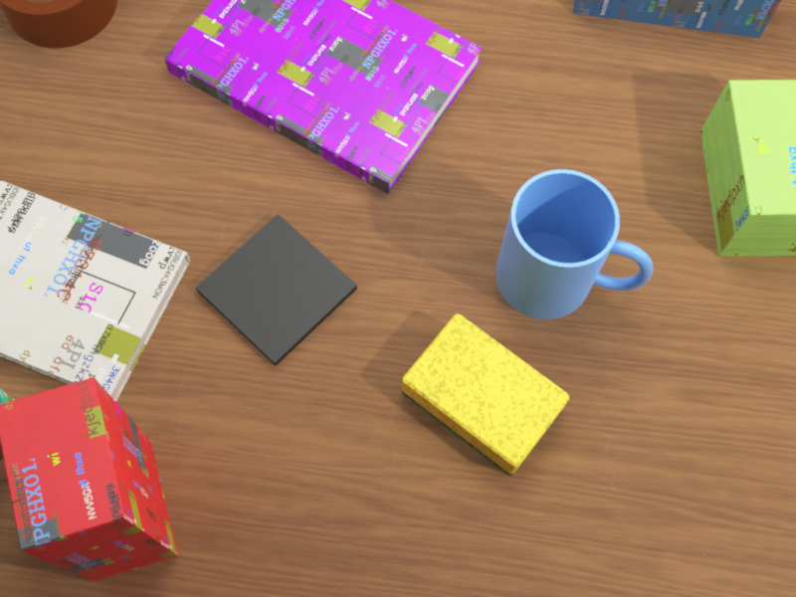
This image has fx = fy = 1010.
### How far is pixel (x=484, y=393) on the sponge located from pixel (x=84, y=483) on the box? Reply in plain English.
Just about 29.8 cm.

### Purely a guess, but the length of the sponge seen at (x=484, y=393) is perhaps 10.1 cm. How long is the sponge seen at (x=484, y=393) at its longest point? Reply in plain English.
Approximately 10.6 cm.

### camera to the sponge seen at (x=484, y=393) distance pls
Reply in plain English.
It's about 75.3 cm away.

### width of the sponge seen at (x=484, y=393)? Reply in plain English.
It measures about 7.4 cm.

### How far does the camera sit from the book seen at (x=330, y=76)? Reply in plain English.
The depth is 86.9 cm.

